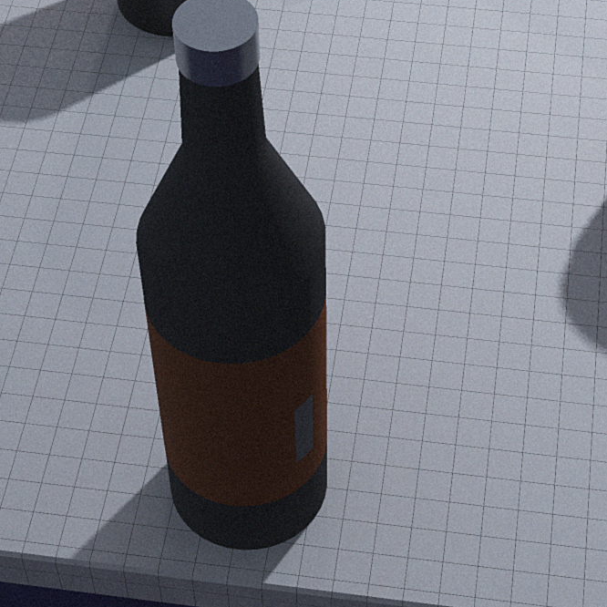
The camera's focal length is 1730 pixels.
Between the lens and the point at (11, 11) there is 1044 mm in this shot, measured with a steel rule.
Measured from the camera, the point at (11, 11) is 1044 mm away.
